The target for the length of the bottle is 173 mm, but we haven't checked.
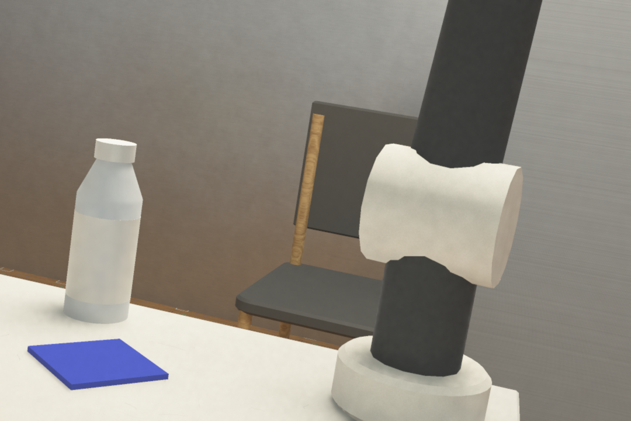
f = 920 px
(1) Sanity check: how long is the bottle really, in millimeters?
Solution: about 137 mm
